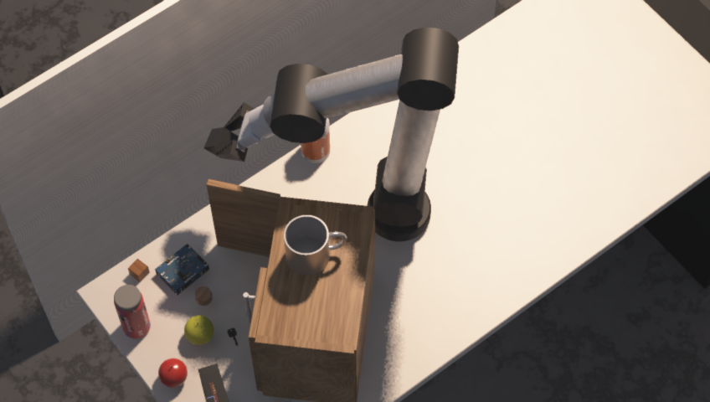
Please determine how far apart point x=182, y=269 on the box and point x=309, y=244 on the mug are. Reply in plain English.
Estimated: 0.39 metres.
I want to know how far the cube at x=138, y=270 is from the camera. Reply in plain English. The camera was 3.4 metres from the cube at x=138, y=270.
The camera is 3.4 metres from the cube at x=138, y=270.
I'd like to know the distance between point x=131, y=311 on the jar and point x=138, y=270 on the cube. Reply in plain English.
0.18 metres
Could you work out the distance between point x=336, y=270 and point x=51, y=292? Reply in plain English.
Straight line: 1.23 metres.
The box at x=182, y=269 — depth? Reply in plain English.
Depth: 3.41 metres.
